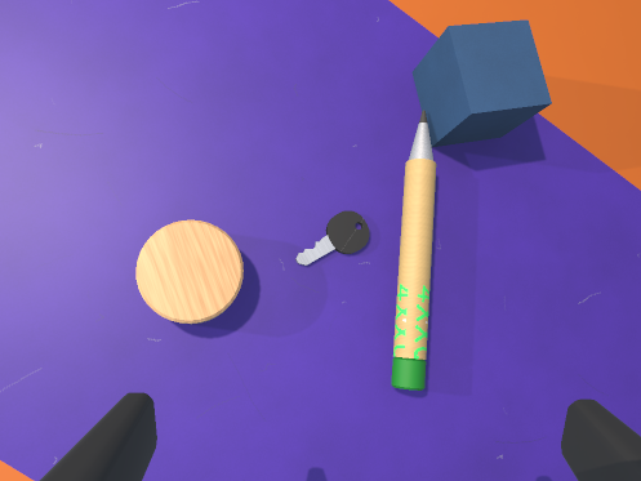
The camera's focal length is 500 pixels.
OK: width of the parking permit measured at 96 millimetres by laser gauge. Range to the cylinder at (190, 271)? I'd estimate 216 millimetres.
